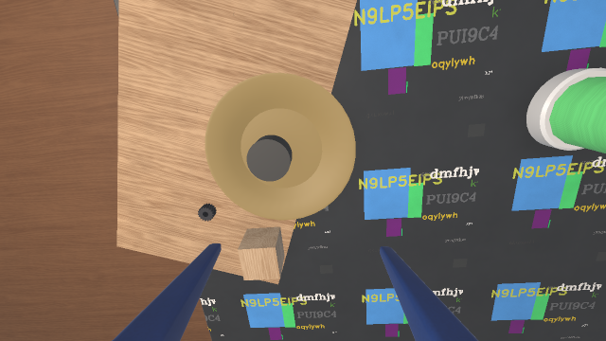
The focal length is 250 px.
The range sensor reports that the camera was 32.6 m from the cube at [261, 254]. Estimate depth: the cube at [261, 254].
32.6 m can't be right. It looks like about 32.6 cm.
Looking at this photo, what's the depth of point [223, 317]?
43.5 cm
